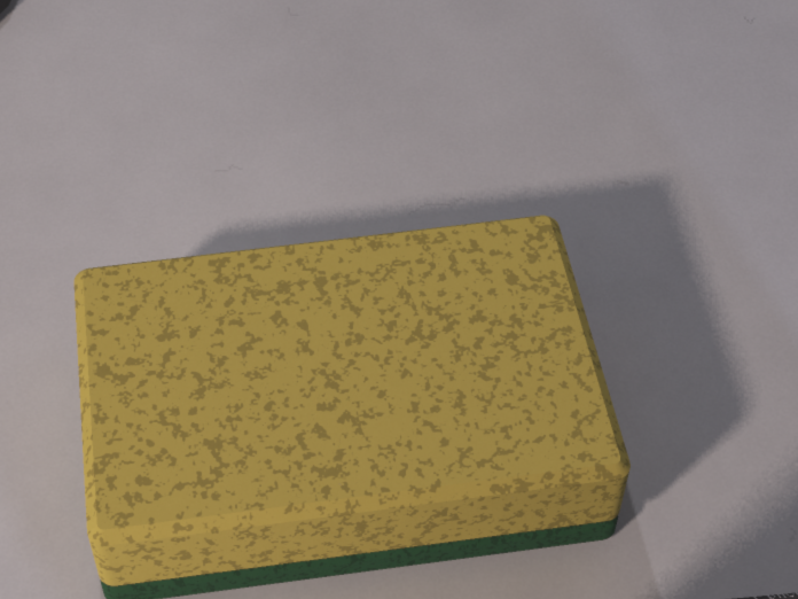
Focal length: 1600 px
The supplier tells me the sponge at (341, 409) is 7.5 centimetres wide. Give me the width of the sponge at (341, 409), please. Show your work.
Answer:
Physical size = 7.5 cm (as stated)
Answer: 7.5 cm
